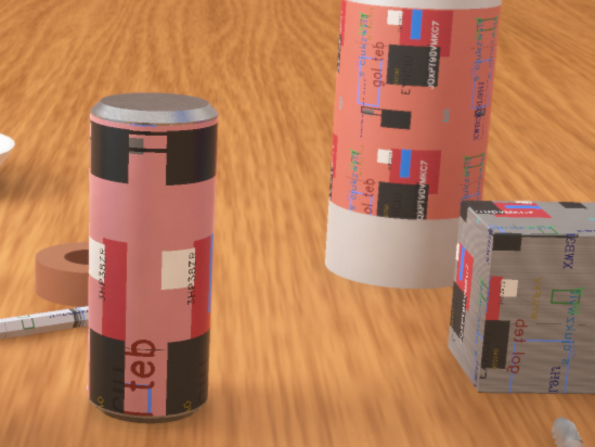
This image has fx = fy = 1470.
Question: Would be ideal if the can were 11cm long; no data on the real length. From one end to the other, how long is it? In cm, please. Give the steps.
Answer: Distance: about 62.1 cm
Endpoints: (150, 422), (154, 92)
Span in pixels = sqrt((154 - 150)^2 + (422 - 92)^2) = 330 px
Actual span = distance * span in pixels / focal length = 62.1 * 330 / 1470 = 13.9 cm
